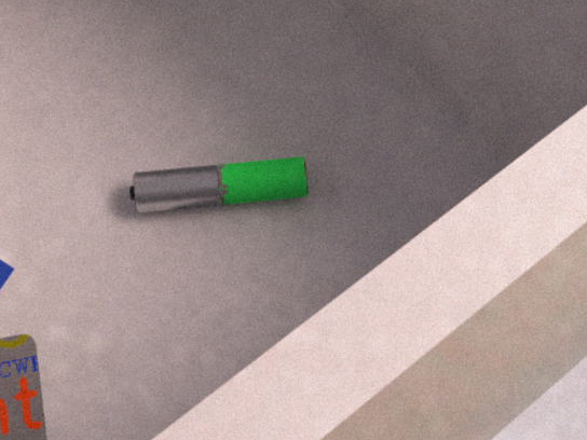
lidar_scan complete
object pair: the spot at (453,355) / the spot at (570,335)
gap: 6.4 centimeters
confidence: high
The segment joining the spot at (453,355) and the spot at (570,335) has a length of 6.4 centimeters.
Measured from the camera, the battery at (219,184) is 23.5 centimeters away.
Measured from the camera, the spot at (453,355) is 13.3 centimeters away.
